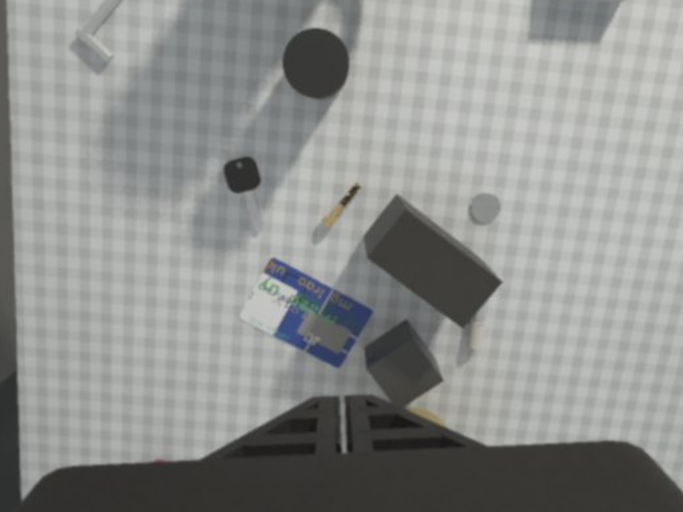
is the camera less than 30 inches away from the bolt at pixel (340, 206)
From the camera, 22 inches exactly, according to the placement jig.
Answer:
Yes
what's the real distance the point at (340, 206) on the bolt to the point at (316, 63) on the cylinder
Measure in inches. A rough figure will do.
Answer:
6
